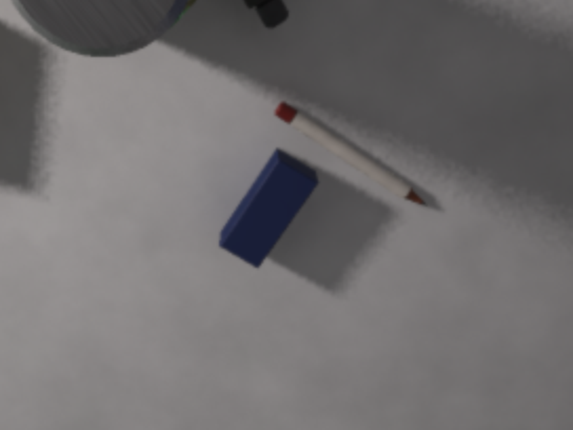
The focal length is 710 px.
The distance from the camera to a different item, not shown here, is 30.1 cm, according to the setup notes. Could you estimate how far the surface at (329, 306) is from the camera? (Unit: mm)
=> 425 millimeters
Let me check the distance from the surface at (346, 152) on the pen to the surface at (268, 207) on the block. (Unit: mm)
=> 51 millimeters
